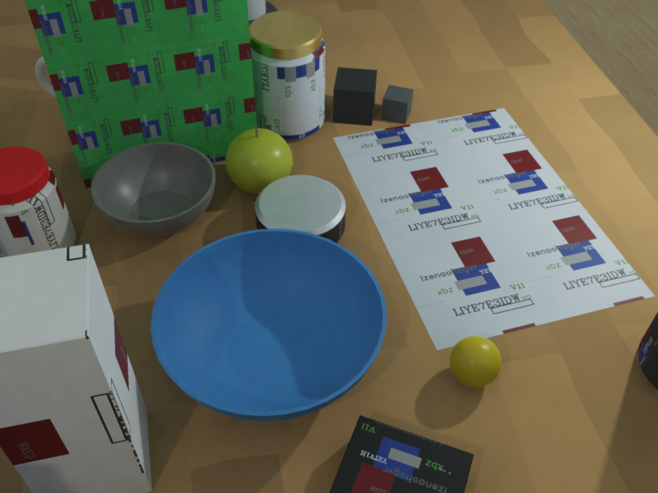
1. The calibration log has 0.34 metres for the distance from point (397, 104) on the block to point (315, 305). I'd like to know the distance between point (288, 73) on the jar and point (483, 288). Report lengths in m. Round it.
Measured in 3D, the distance from point (288, 73) on the jar to point (483, 288) is 0.34 metres.
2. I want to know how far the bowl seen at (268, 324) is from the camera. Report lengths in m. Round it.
Along the camera's viewing axis, the bowl seen at (268, 324) is 0.68 metres out.
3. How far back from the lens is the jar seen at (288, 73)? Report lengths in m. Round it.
Measured from the camera, the jar seen at (288, 73) is 0.81 metres away.
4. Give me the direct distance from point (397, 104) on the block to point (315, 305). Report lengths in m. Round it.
As the crow flies, point (397, 104) on the block to point (315, 305) is 0.34 metres.
